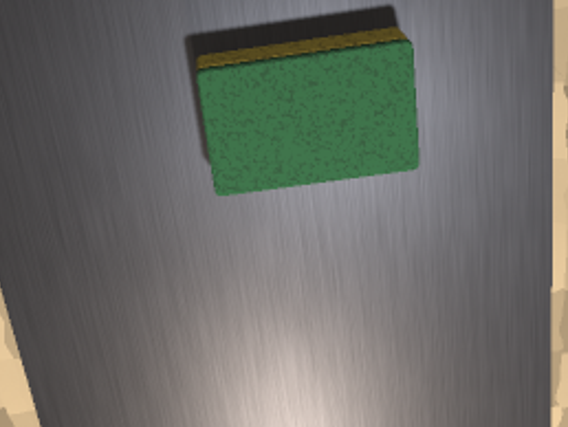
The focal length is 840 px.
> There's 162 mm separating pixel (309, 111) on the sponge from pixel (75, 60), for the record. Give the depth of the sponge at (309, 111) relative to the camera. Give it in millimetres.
549 mm
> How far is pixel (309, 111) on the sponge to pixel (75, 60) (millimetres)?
162 mm
